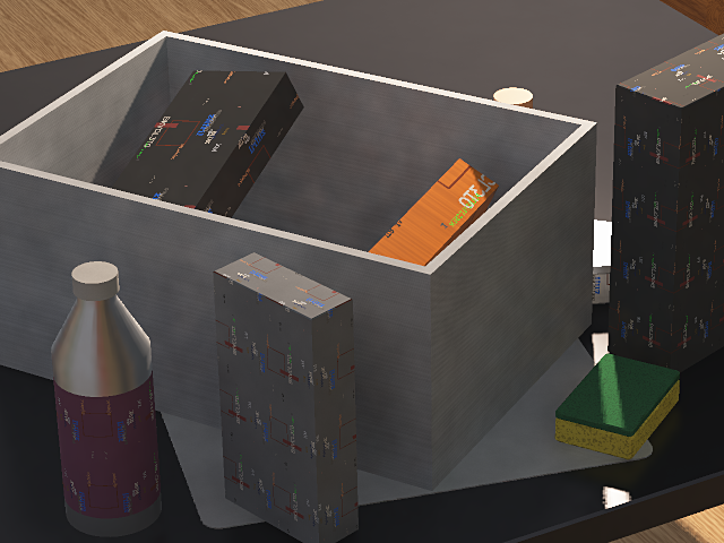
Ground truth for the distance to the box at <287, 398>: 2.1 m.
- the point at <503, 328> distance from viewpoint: 2.29 m
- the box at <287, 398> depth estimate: 2.1 m
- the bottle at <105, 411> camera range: 2.12 m
